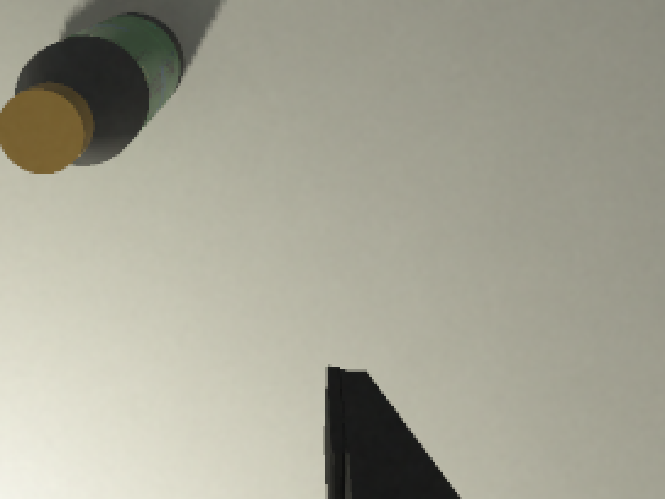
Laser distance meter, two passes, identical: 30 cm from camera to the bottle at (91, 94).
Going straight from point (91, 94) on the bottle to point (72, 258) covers 17.4 cm.
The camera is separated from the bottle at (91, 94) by 30 cm.
